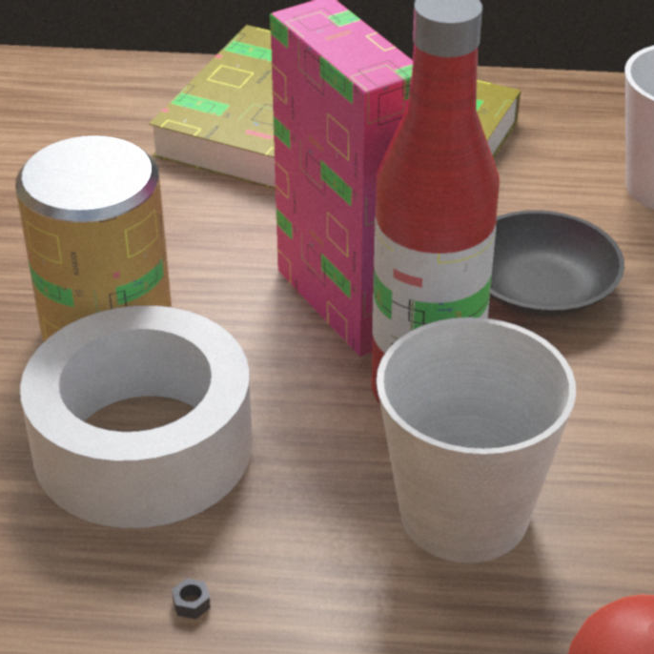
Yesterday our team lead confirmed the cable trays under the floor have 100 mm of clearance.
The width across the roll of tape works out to 109 mm.
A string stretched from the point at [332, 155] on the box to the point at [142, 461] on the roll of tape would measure 189 mm.
